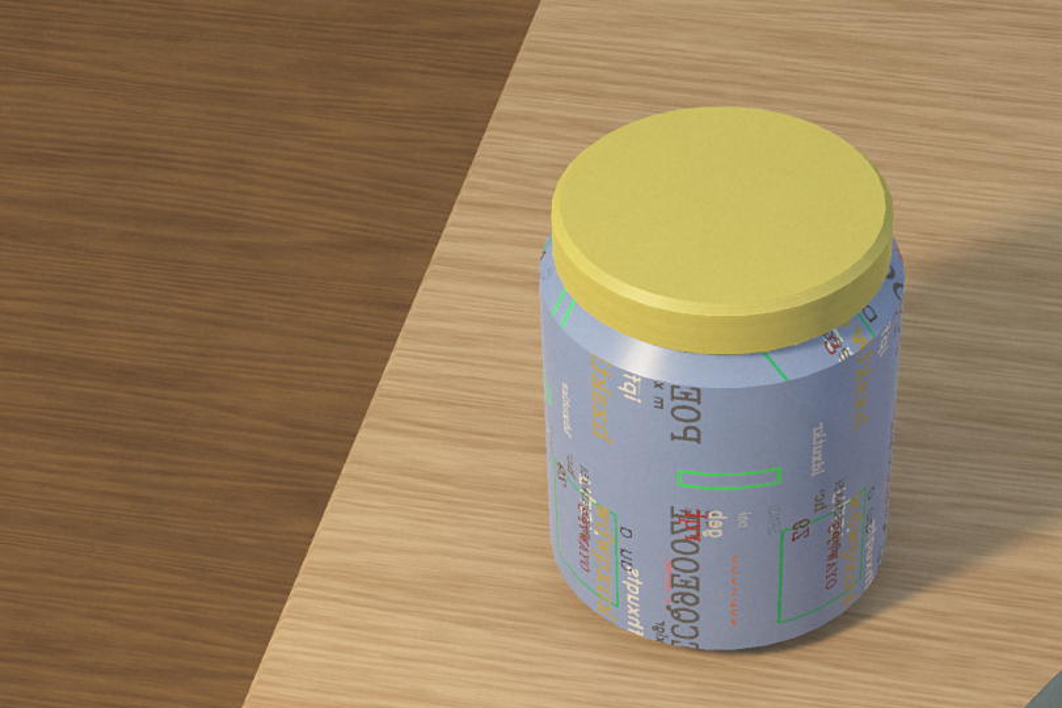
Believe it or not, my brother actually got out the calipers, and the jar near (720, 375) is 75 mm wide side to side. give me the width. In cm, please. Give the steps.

Actual span = 7.5 cm (given)
So the width is 7.5 cm.
